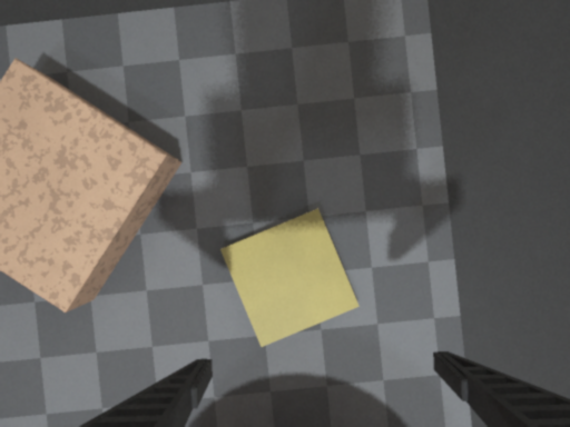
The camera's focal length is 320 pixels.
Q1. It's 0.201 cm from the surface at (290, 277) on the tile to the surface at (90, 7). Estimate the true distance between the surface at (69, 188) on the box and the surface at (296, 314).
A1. 0.139 m

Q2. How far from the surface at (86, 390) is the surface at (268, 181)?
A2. 0.166 m

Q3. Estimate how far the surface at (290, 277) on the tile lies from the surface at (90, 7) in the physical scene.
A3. 0.201 cm can't be right. It looks like about 0.201 m.

